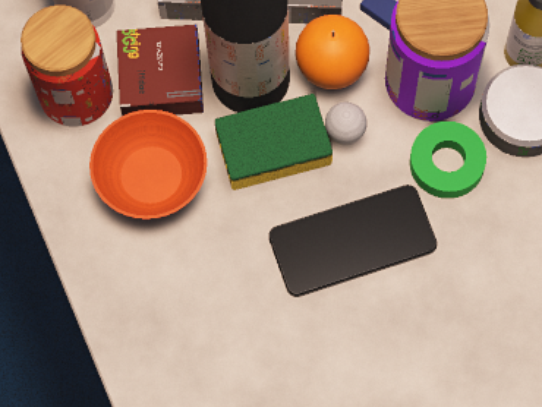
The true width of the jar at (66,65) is 0.07 metres.
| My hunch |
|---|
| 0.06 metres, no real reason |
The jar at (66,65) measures 0.07 metres across.
